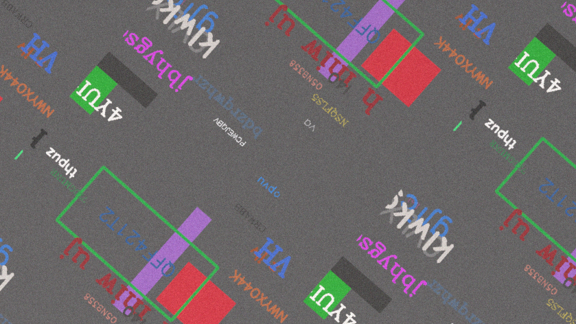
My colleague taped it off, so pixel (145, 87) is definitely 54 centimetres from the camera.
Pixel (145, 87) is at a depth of 54 centimetres.
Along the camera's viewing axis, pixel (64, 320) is 54 centimetres out.
